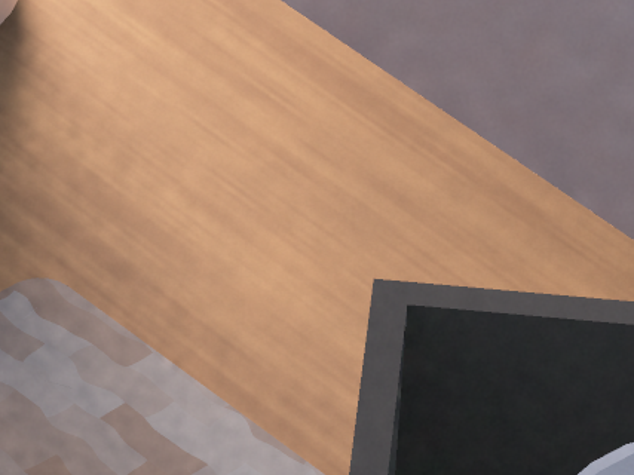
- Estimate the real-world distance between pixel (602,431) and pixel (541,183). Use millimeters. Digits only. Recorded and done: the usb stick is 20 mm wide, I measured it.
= 237
